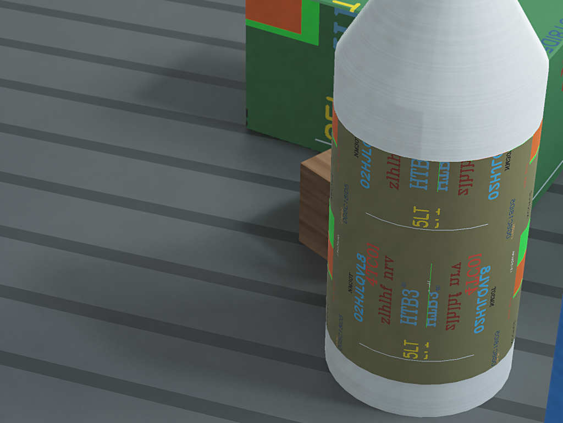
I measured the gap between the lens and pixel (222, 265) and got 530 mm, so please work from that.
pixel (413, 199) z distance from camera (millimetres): 424
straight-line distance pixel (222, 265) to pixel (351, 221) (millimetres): 98
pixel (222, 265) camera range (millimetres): 530
